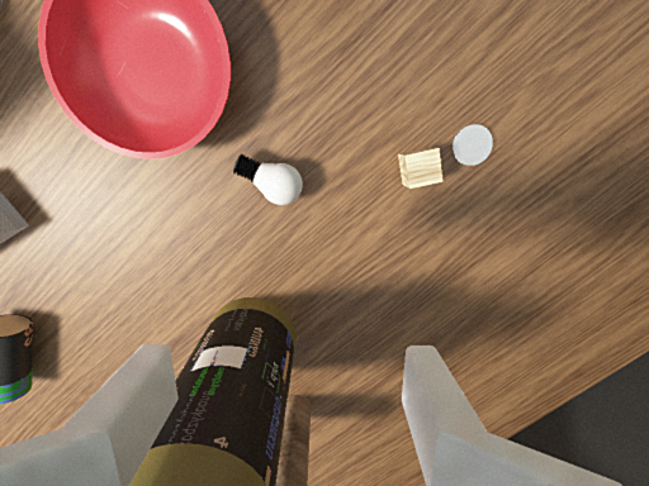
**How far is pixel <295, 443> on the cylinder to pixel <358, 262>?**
115 mm or so.

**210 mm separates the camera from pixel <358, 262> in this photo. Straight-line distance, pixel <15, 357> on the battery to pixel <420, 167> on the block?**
It comes to 265 mm.

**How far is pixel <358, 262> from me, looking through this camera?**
210 mm from the camera.

